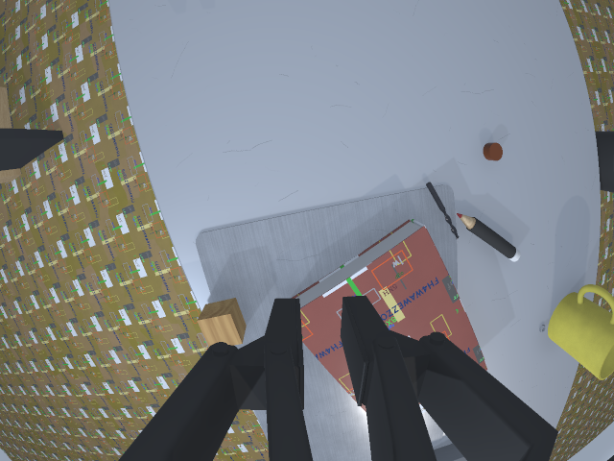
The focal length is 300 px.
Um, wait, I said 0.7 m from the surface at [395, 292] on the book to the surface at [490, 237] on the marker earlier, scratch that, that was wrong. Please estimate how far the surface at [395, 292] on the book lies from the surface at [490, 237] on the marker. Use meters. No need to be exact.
0.11 m
